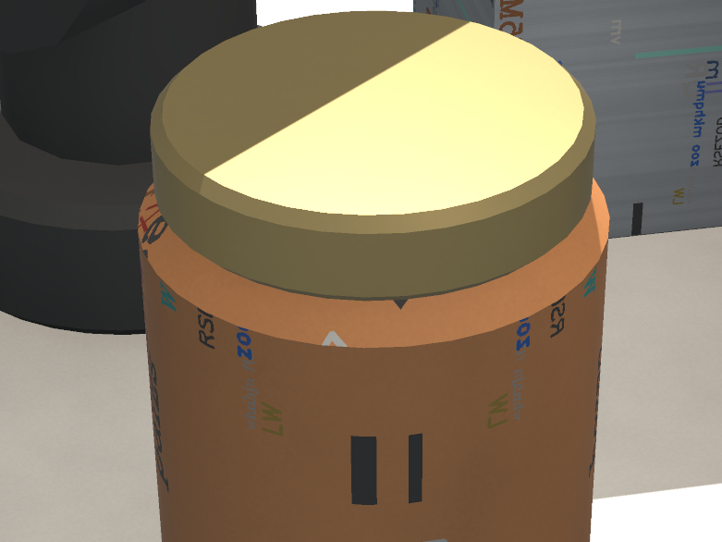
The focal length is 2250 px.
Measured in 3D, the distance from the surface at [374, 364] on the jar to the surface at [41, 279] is 19.3 cm.
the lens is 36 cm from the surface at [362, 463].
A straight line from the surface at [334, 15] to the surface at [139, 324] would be 15.9 cm long.
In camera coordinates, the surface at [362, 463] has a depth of 36 cm.
